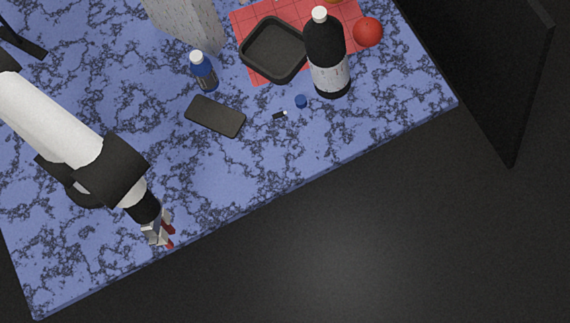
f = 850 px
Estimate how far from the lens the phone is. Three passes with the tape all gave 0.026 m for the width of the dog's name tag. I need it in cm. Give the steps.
Real size: about 6.7 cm
Endpoints: (209, 128), (221, 103)
Apparent size = sqrt((221 - 209)^2 + (128 - 103)^2) = 28 px
Distance = focal length * real size / apparent size = 850 * 6.7 / 28 = 203.4 cm
